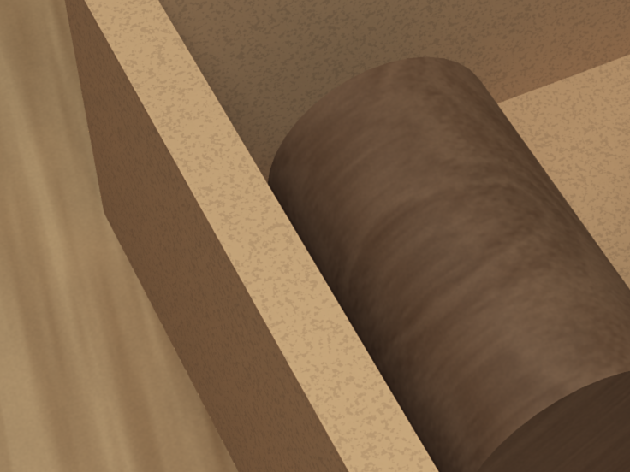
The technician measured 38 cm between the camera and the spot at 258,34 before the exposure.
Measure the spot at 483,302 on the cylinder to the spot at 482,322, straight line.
0.4 cm
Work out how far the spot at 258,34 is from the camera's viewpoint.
38 cm
